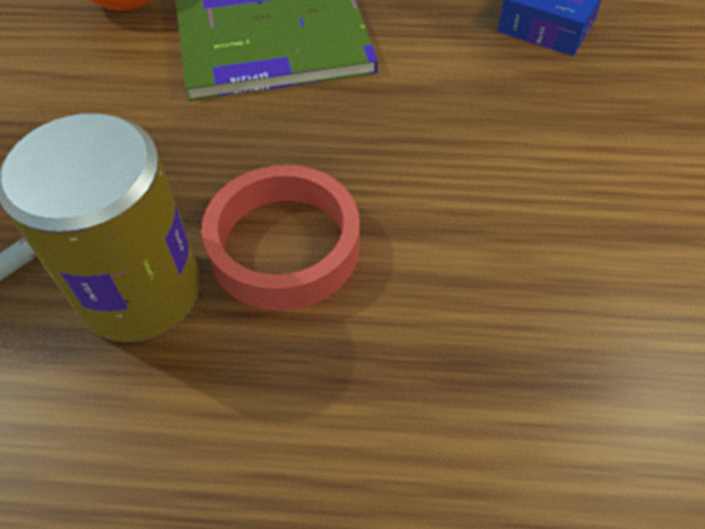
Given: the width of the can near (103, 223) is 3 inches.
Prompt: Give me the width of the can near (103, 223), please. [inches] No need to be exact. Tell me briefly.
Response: For the can near (103, 223), the width is 3 inches.

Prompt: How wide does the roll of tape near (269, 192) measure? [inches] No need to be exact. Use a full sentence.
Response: The width of the roll of tape near (269, 192) is 4 inches.

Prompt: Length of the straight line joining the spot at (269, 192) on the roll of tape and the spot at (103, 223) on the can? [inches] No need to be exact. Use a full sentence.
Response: A string stretched from the spot at (269, 192) on the roll of tape to the spot at (103, 223) on the can would measure 6 inches.

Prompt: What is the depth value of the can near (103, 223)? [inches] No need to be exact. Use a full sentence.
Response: The range from the camera to the can near (103, 223) is 12 inches.

